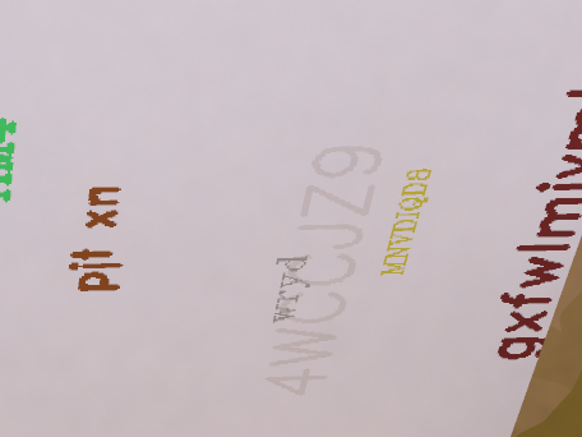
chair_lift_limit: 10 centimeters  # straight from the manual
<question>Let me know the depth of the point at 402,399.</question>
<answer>38.8 centimeters</answer>
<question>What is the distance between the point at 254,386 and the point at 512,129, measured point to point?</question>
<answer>6.4 centimeters</answer>
